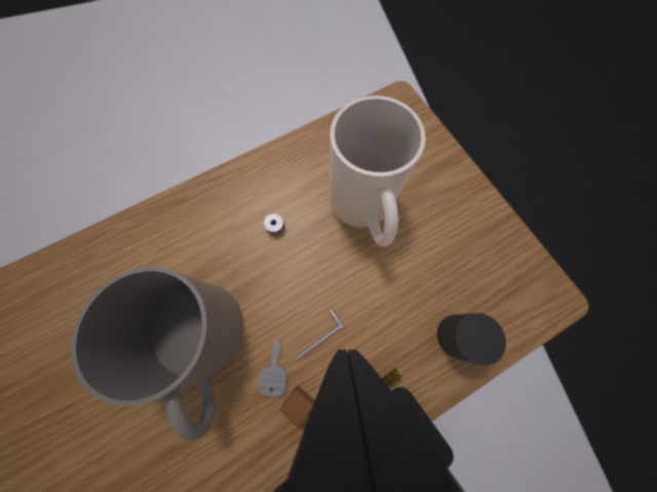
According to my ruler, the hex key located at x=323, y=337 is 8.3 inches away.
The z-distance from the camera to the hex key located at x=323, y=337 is 8.3 inches.
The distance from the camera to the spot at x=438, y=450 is 7.4 inches.
